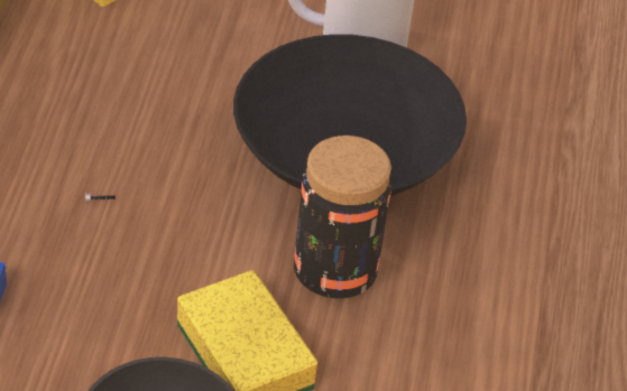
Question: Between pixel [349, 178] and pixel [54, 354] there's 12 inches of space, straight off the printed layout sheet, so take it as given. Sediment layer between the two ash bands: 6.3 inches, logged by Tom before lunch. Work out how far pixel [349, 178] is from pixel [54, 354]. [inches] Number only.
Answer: 12

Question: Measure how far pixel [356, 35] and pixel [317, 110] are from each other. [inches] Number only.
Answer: 3.4

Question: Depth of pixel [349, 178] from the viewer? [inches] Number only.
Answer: 56.2

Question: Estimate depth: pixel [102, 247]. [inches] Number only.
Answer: 60.7

